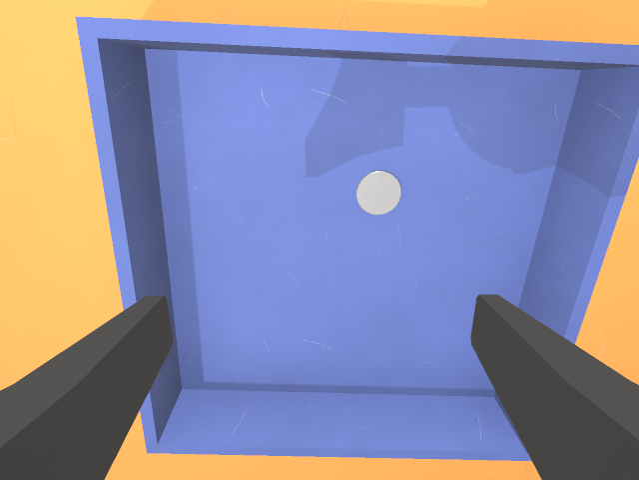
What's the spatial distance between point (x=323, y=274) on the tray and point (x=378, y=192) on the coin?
around 5.7 cm
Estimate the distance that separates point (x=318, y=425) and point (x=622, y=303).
around 20 cm
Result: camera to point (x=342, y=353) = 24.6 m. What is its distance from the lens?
24.6 m can't be right. It looks like about 24.6 cm.
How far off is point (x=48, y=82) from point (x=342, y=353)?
around 21.6 cm
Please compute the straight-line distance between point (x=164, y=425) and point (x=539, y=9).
around 29.1 cm
